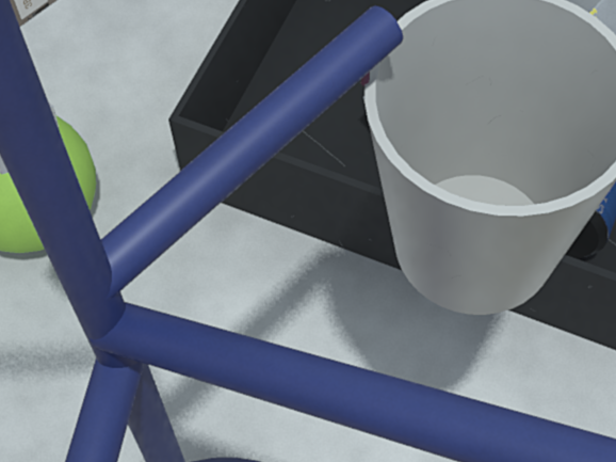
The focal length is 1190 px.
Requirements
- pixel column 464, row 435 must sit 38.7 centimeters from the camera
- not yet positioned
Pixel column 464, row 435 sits 24.6 centimeters from the camera.
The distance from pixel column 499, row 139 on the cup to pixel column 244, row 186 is 29.5 centimeters.
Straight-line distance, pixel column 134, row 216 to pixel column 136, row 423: 9.2 centimeters.
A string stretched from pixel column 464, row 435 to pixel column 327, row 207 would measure 41.5 centimeters.
